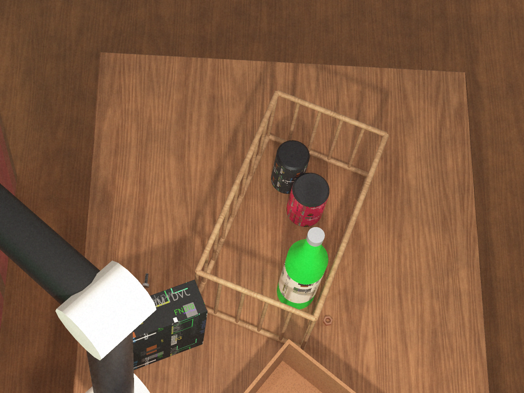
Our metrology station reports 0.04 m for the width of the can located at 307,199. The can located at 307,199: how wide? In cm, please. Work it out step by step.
Actual span: about 4.0 cm (your figure)
So the width is 4.0 cm.
